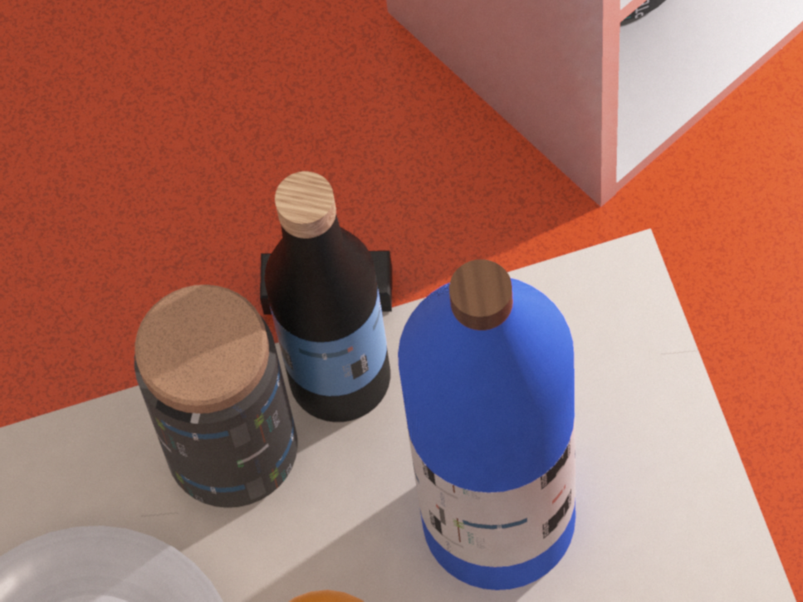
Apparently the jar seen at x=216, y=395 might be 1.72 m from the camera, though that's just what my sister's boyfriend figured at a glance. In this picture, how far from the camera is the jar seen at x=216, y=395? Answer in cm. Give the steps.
Real size ≈ 7.5 cm
Endpoints: (149, 412), (283, 379)
Apparent size = √((283 - 149)² + (412 - 379)²) = 138 px
Focal length ≈ 2810 px
Distance = focal length × real size / apparent size = 2810 × 7.5 / 138 = 152.7 cm
